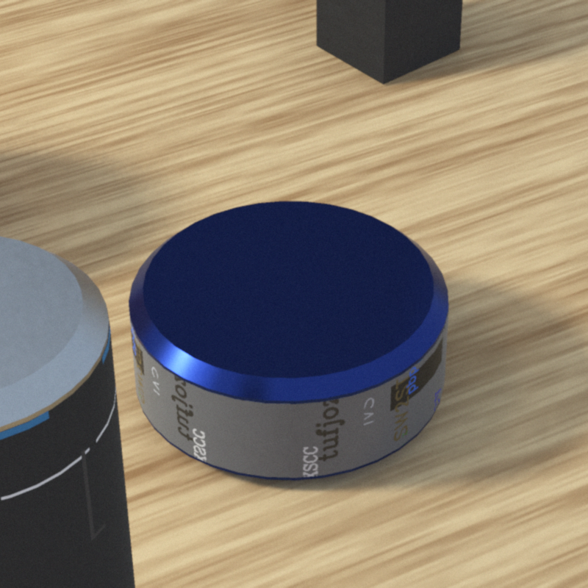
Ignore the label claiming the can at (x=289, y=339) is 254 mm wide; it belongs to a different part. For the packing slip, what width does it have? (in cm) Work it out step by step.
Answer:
Depth: about 43.9 cm
Edge pixels: (133, 354), (447, 326)
Size in pixels = sqrt((447 - 133)^2 + (354 - 326)^2) = 315 px
Focal length: about 1690 px
Real size = depth * size in pixels / focal length = 43.9 * 315 / 1690 = 8.2 cm
